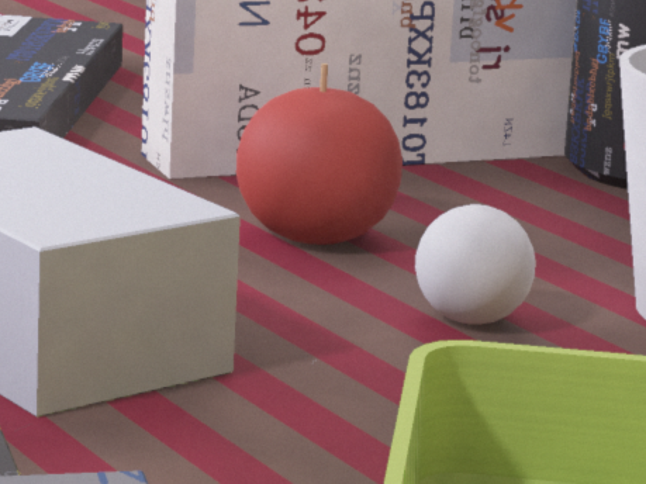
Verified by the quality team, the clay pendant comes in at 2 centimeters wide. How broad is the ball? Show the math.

Distance: about 74.1 cm
Opposite edges: (422, 291), (528, 238)
Apparent span = sqrt((528 - 422)^2 + (291 - 238)^2) = 119 px
Focal length: about 2250 px
True span = distance * apparent span / focal length = 74.1 * 119 / 2250 = 3.9 cm
